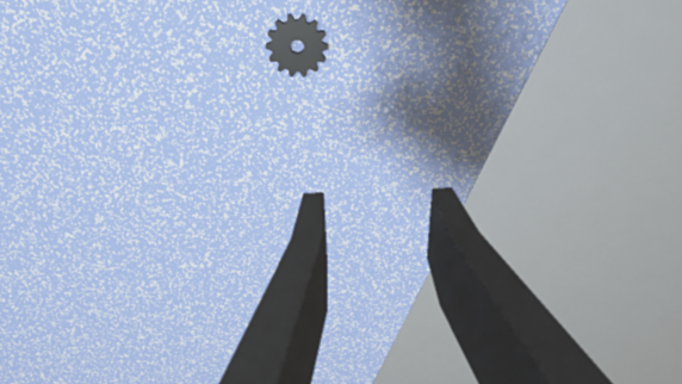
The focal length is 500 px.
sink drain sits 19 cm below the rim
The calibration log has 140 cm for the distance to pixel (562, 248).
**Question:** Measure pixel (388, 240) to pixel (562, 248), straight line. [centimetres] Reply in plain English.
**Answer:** I get 116.8 cm.

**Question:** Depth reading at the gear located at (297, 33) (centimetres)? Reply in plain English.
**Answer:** 30.4 cm from the camera.

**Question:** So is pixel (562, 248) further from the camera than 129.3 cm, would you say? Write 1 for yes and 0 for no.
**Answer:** 1

